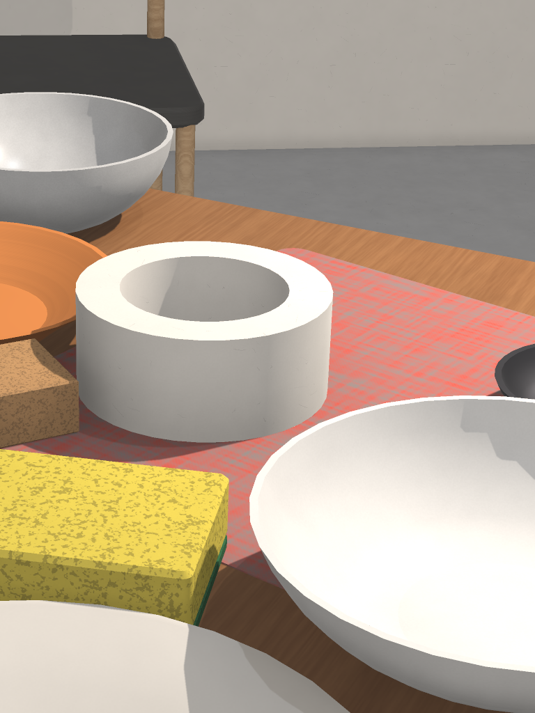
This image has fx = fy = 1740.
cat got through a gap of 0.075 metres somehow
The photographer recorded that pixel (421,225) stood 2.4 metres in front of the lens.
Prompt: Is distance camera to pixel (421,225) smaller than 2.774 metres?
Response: Yep

